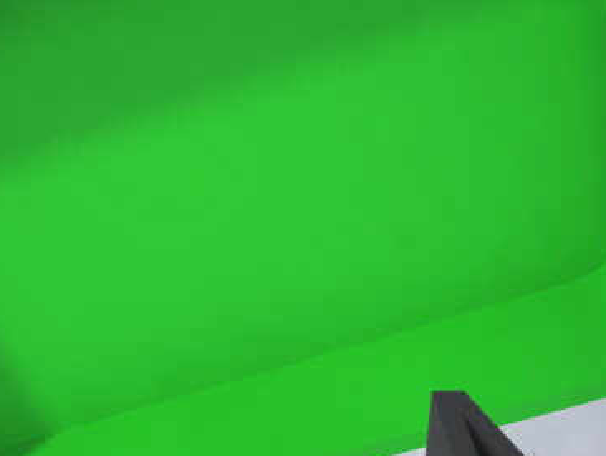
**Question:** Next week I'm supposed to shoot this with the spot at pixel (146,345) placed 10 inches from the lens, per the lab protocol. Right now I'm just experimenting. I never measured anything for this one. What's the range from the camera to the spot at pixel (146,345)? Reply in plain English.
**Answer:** Estimated at 9 inches.

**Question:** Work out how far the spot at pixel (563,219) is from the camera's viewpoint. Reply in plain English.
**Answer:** I'd say 8.6 inches.

